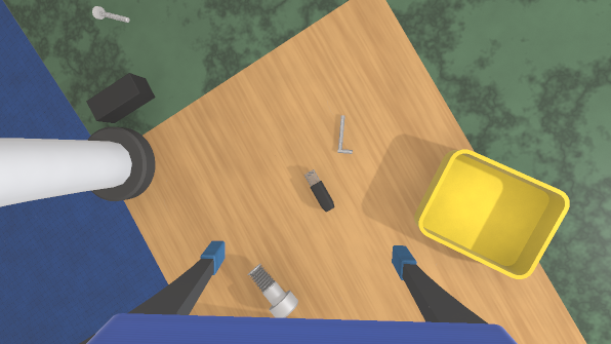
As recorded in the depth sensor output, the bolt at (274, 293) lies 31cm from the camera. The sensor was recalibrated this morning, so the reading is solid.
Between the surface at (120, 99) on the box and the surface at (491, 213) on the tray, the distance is 35cm.
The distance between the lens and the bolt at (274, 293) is 31cm.
